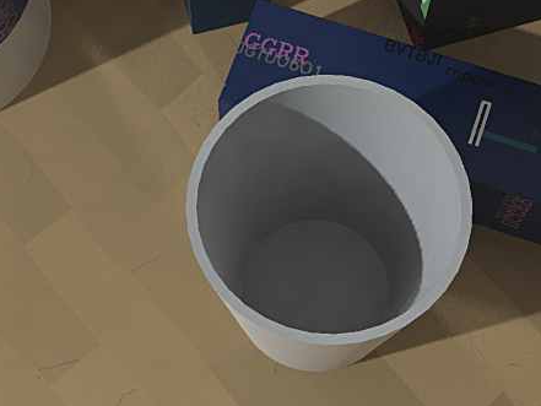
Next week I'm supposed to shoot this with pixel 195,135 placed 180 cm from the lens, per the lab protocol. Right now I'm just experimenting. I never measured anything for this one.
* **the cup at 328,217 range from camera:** 45.7 cm
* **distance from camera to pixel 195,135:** 47.4 cm
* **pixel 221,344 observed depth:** 44.9 cm
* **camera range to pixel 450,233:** 37.7 cm
